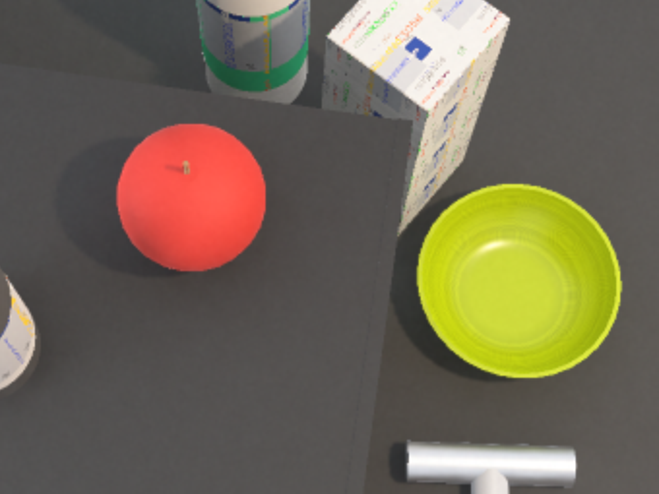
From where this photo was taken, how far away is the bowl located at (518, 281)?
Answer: About 943 mm
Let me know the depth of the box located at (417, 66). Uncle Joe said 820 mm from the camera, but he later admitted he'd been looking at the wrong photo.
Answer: About 760 mm
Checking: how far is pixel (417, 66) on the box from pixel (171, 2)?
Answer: About 313 mm
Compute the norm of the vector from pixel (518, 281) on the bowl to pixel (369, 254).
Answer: About 325 mm
